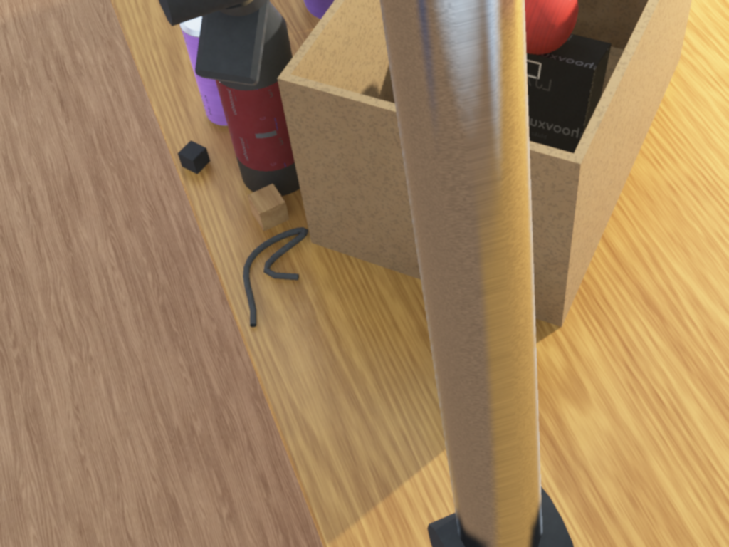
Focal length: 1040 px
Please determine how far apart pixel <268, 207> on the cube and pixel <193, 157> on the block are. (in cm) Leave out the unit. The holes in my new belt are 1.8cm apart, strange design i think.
11.7

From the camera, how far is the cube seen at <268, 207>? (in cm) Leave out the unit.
102.9

